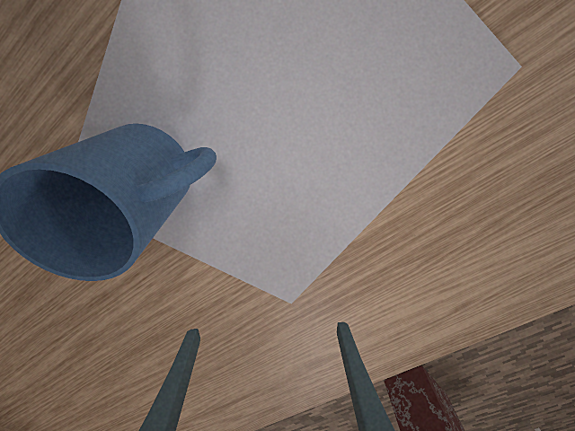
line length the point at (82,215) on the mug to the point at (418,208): 10.4 inches
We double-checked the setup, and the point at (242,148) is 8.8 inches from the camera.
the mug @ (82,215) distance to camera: 7.6 inches
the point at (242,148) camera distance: 8.8 inches
